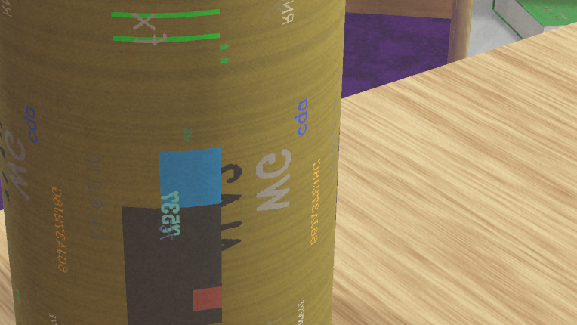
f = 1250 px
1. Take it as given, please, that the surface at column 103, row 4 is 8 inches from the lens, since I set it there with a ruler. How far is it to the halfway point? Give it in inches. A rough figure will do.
4 inches
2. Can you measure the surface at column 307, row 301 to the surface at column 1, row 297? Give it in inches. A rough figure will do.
~3 inches
